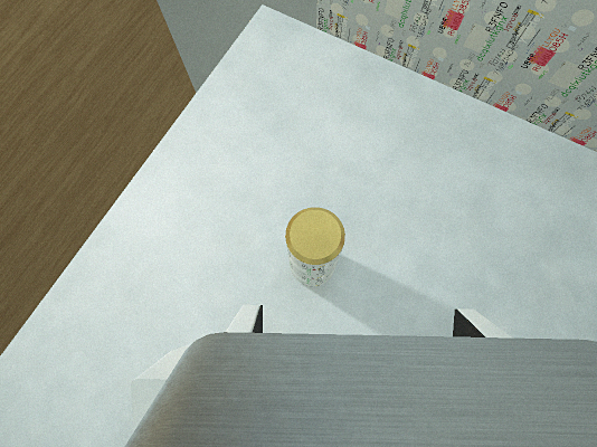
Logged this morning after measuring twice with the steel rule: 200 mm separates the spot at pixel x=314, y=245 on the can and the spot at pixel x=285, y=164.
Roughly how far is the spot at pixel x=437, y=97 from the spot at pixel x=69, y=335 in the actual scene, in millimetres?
554
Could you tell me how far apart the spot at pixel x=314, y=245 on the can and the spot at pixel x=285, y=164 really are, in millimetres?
200
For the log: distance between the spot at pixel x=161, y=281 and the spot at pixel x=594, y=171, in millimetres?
561
